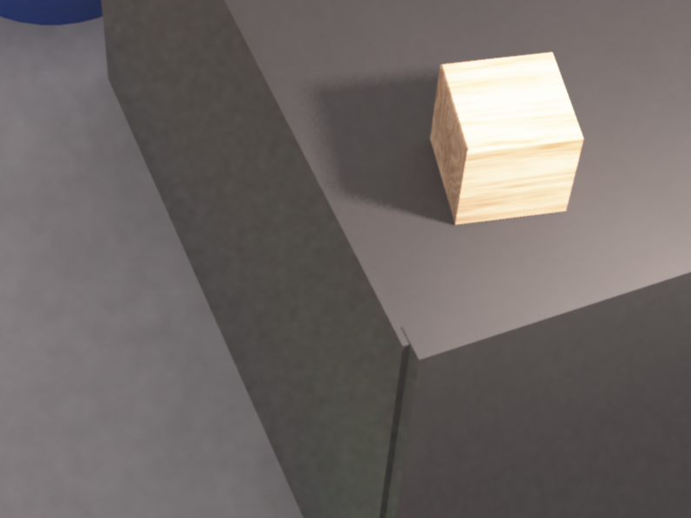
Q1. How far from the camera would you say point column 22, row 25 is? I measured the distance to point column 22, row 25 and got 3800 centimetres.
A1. It looks closer to 125.2 centimetres, so I'd double-check that 3800 centimetres.

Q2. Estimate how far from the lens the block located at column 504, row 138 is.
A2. roughly 73.6 centimetres

